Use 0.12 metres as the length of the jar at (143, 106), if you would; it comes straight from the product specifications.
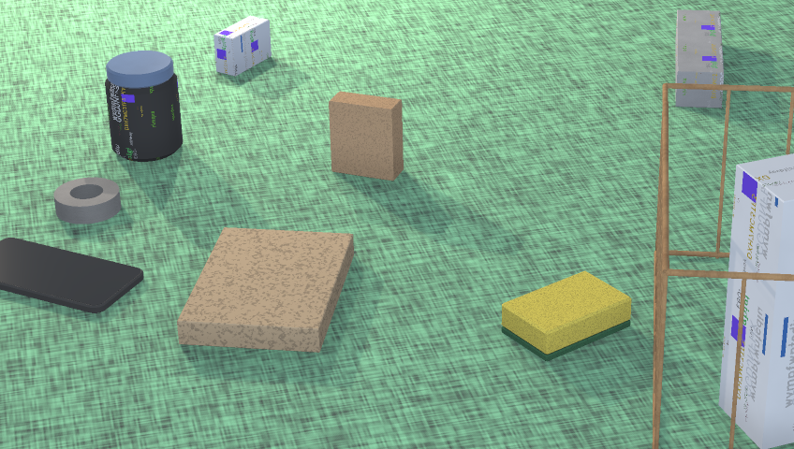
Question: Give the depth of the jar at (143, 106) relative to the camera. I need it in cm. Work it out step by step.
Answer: Actual span: about 12.0 cm, as given
Endpoints: (138, 50), (148, 161)
Span in pixels = sqrt((148 - 138)^2 + (161 - 50)^2) = 111 px
Focal length: about 1770 px
Depth = focal length * actual span / span in pixels = 1770 * 12.0 / 111 = 191.4 cm
